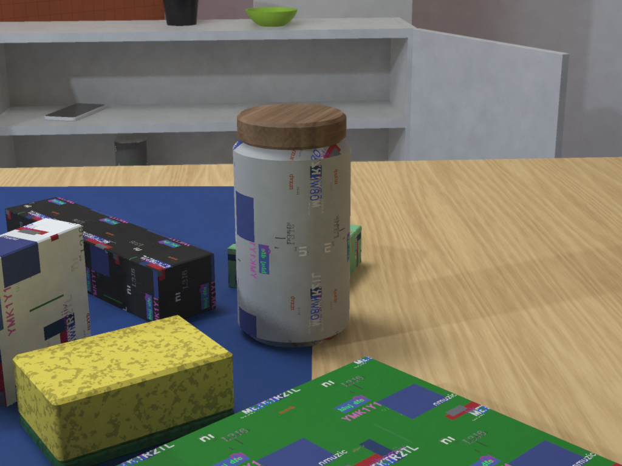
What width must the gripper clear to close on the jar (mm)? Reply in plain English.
Somewhere near 67 mm.
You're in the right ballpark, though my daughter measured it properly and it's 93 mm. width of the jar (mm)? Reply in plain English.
93 mm wide.
